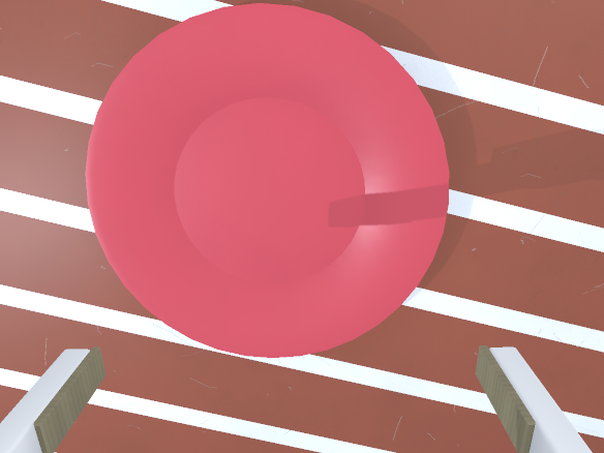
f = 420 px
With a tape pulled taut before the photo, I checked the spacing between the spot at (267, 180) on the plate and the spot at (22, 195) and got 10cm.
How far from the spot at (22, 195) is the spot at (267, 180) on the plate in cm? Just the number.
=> 10
